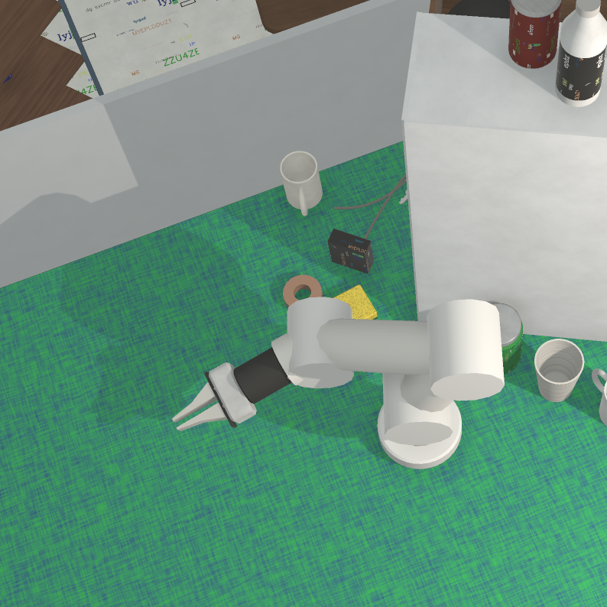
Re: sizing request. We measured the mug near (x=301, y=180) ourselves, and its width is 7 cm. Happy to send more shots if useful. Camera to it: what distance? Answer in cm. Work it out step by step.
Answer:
True span = 7.0 cm (as stated)
Opposite edges: (284, 186), (319, 178)
Span in pixels = sqrt((319 - 284)^2 + (186 - 178)^2) = 36 px
Focal length ≈ 1390 px
Distance from the camera = focal length * true span / span in pixels = 1390 * 7.0 / 36 = 270.3 cm
